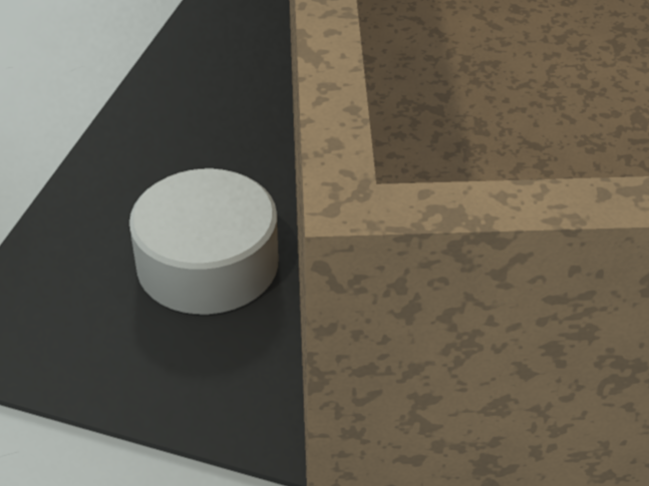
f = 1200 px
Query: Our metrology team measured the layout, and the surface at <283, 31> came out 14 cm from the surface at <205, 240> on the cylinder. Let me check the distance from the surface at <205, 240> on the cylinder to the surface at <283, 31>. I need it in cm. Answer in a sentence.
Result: No need to estimate: it's 14 cm.
